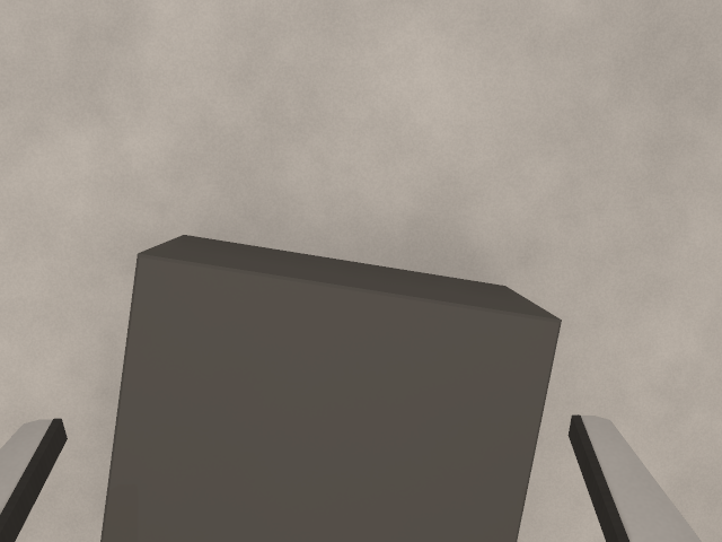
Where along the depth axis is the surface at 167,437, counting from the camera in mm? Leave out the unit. 194
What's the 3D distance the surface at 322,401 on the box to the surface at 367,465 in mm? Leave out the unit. 22
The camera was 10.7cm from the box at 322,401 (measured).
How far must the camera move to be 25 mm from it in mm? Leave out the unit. 82
